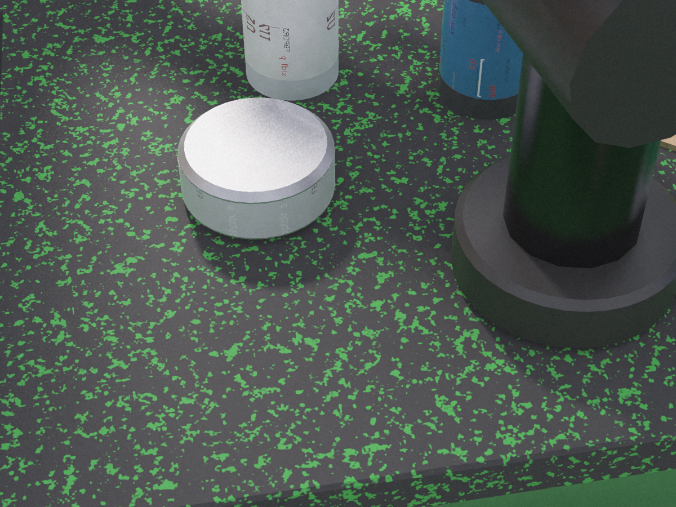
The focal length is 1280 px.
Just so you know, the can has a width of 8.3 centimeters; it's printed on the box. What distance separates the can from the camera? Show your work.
Physical size ~ 8.3 cm, as given
Edge pixels: (178, 168), (334, 168)
Size in the image = 334 - 178 = 156 px
Depth = focal length * physical size / size in the image = 1280 * 8.3 / 156 = 68.1 cm
